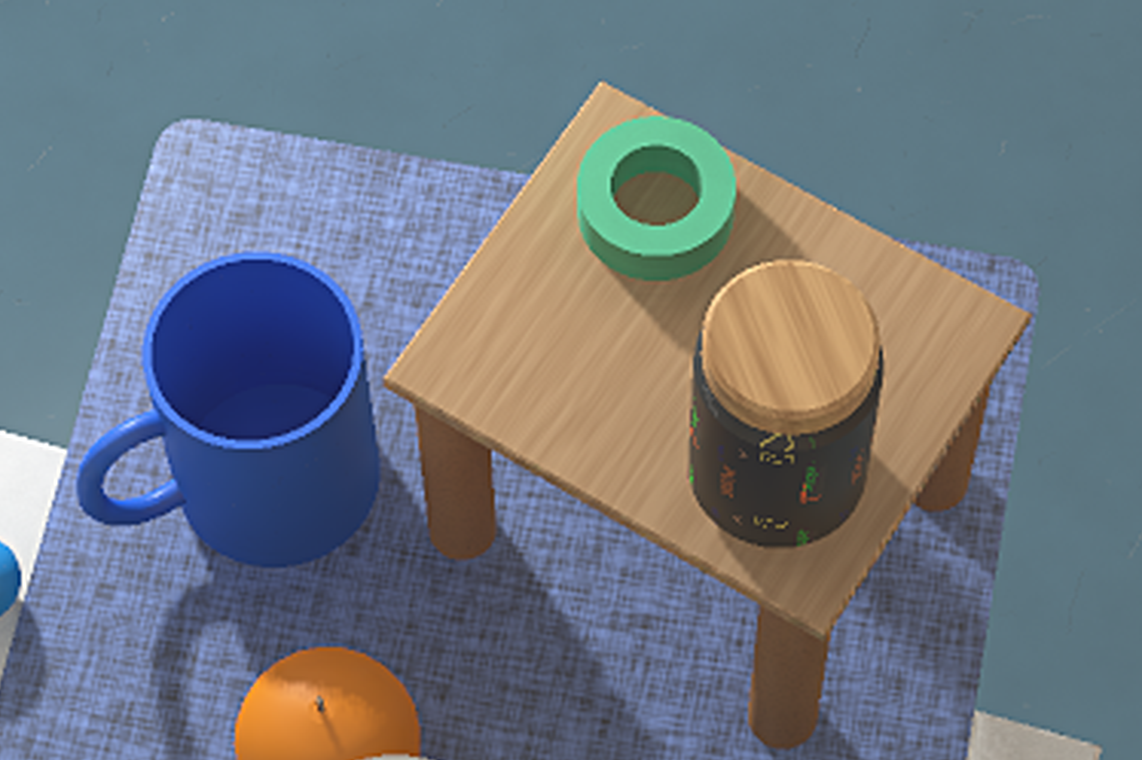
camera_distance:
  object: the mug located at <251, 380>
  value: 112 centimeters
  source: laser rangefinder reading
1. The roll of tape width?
5 centimeters
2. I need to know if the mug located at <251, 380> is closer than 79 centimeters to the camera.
no
